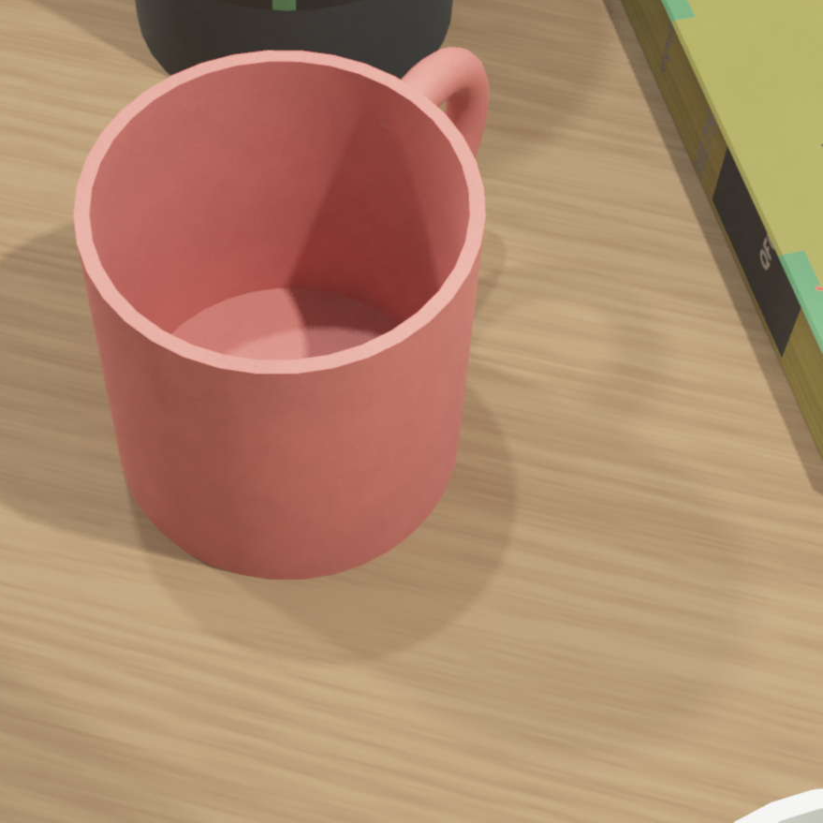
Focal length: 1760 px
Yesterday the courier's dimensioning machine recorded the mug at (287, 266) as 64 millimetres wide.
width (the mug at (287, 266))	64 millimetres
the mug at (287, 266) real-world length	98 millimetres
